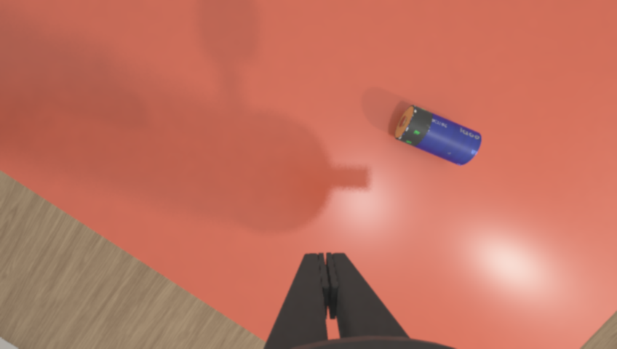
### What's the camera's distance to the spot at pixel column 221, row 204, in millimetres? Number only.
210

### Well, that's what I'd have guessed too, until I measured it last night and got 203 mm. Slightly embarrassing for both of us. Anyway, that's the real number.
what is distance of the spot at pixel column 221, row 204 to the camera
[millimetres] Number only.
203

